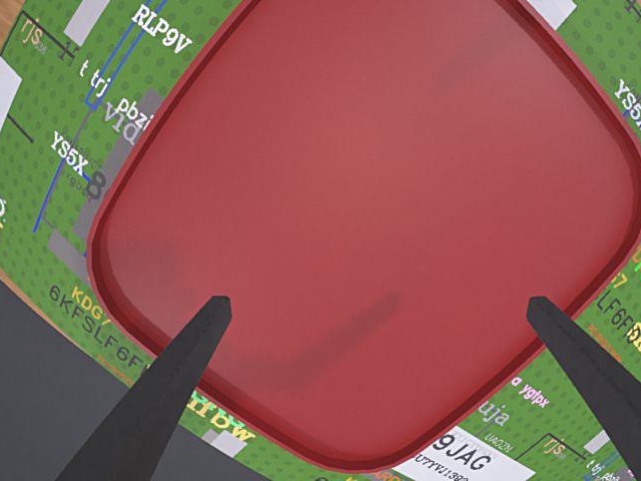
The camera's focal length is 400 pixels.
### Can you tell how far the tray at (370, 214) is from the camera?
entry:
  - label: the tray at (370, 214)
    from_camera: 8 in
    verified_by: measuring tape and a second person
That's 8 in.

